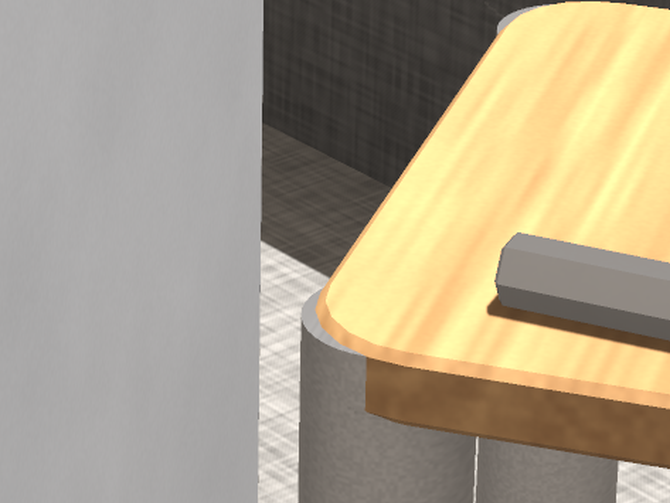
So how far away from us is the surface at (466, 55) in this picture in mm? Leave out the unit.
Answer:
614
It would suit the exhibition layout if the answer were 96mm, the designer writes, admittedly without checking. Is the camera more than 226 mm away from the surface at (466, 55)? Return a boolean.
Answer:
true
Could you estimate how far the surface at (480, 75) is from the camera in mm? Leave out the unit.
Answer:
378
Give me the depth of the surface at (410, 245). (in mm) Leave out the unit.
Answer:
338
